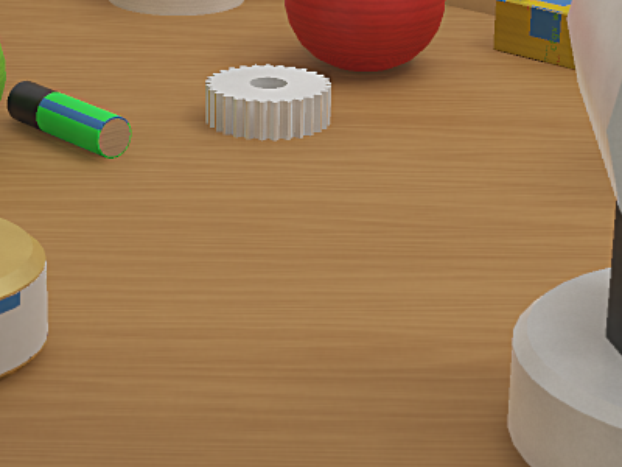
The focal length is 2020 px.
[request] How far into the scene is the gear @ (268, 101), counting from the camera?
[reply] 86.6 cm
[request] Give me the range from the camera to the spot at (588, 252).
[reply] 75.7 cm
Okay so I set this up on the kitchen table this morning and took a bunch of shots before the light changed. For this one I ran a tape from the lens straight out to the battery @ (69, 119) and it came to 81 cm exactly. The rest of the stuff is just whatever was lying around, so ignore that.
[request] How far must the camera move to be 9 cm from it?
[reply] 72 cm
